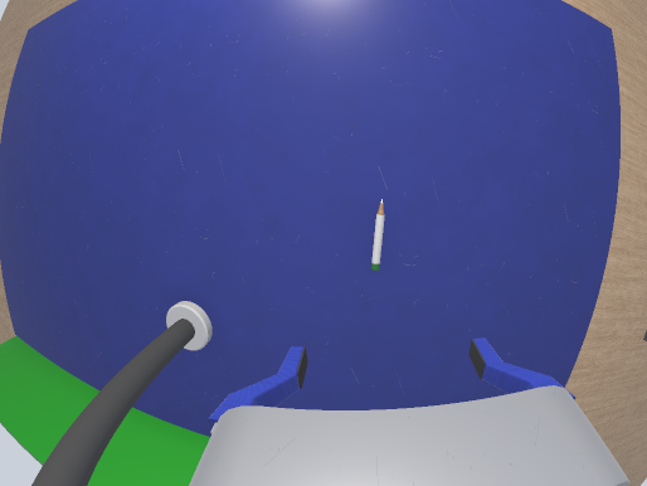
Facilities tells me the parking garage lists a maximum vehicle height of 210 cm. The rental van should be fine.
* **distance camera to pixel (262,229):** 45 cm
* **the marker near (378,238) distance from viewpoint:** 42 cm
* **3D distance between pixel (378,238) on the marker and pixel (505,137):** 26 cm
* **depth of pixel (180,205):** 46 cm
